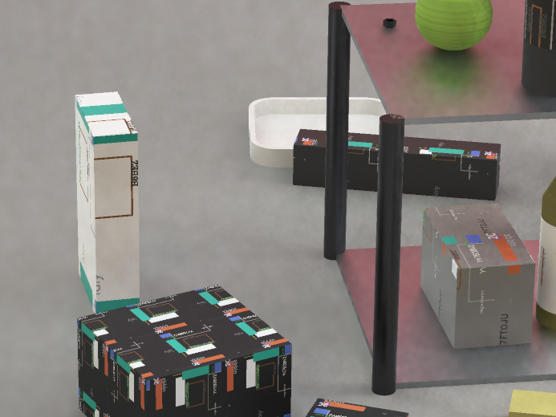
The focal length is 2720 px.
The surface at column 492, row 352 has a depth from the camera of 2.27 m.
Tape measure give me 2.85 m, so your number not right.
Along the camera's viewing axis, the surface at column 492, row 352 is 2.85 m out.
